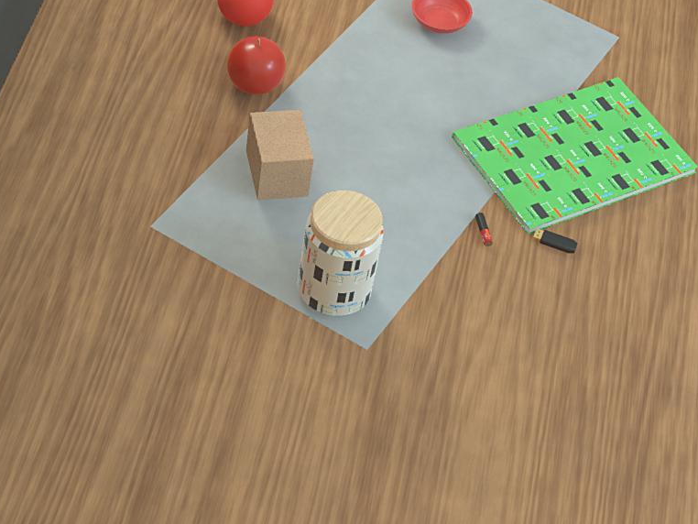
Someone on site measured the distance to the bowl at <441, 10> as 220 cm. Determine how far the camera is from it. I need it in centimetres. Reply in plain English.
In camera coordinates, the bowl at <441, 10> has a depth of 220 cm.

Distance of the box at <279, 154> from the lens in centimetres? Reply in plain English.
The z-distance from the camera to the box at <279, 154> is 191 cm.

